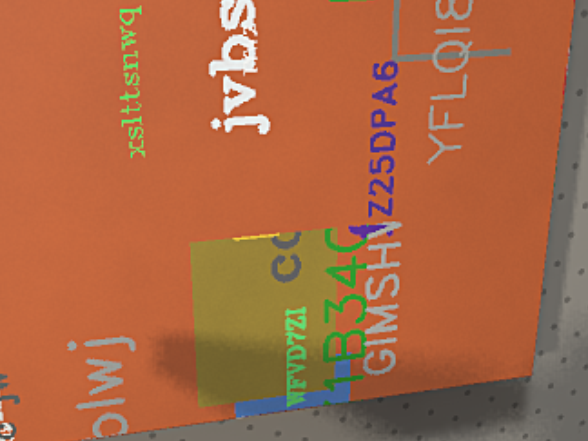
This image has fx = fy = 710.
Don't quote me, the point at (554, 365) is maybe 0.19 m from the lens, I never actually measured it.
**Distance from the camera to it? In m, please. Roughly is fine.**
0.25

